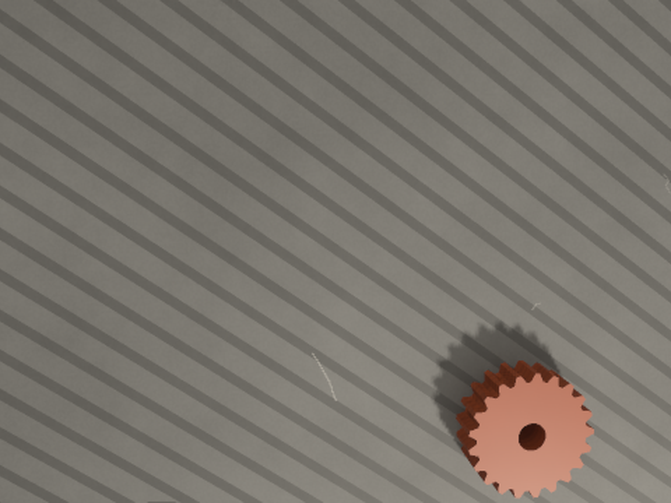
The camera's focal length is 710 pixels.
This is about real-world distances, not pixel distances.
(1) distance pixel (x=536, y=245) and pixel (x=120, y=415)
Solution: 0.131 metres
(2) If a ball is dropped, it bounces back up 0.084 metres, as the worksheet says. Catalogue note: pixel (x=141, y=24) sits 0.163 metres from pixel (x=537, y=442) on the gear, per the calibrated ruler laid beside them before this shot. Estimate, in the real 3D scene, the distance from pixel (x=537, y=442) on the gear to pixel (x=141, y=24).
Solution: 0.163 metres
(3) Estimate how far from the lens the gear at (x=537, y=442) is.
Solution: 0.211 metres
